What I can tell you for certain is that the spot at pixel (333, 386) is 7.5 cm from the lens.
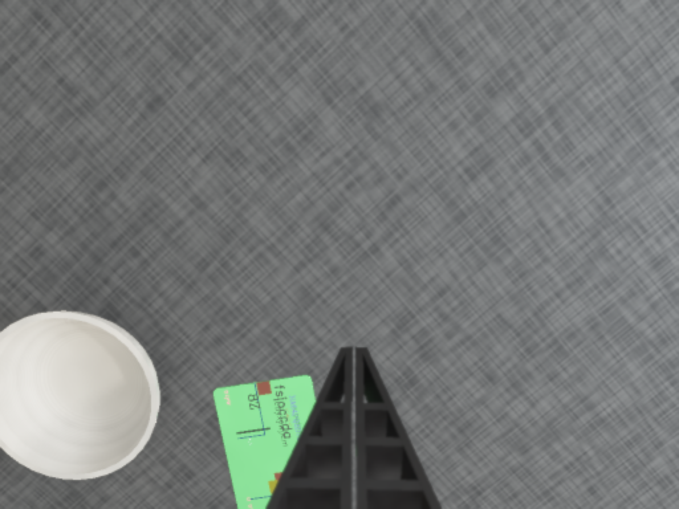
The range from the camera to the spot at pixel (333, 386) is 7.5 cm.
